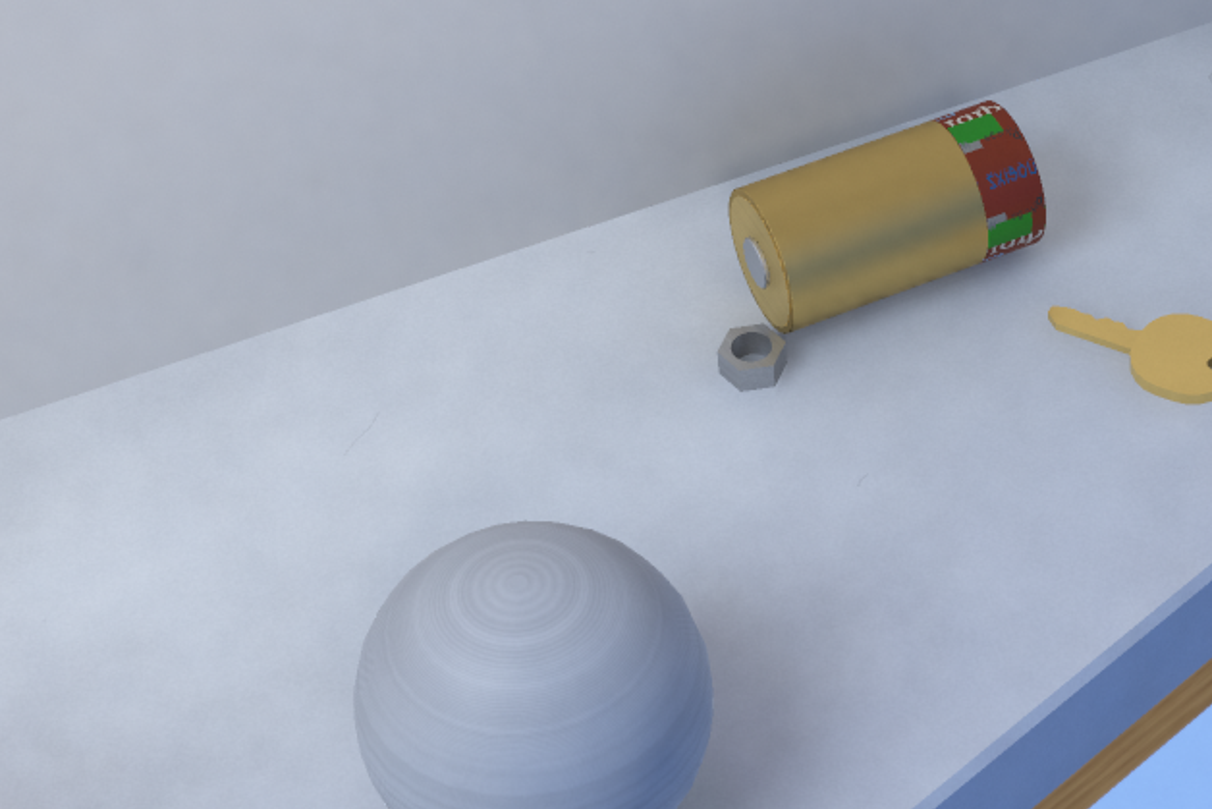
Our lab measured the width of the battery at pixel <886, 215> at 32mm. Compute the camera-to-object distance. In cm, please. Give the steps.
Physical size = 3.2 cm (your figure)
Opposite edges: (864, 145), (913, 286)
Size in pixels = sqrt((913 - 864)**2 + (286 - 145)**2) = 149 px
Focal length ~ 3730 px
Depth = focal length * physical size / size in pixels = 3730 * 3.2 / 149 = 80.1 cm
